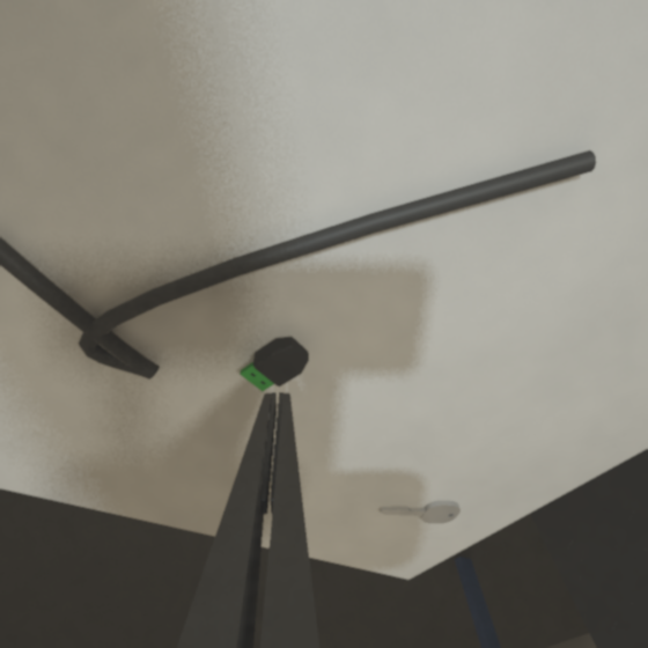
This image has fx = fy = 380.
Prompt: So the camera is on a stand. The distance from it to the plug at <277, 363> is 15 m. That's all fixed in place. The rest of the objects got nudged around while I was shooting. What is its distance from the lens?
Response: It looks closer to 15.3 cm, so I'd double-check that 15 m.

